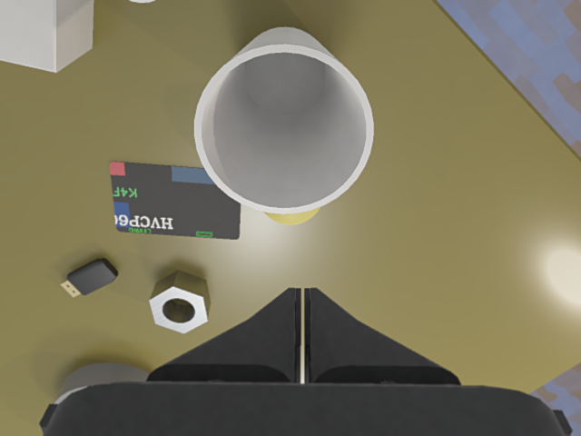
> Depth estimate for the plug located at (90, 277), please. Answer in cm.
about 36.3 cm
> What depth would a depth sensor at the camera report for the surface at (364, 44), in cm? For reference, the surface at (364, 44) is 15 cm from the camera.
15 cm
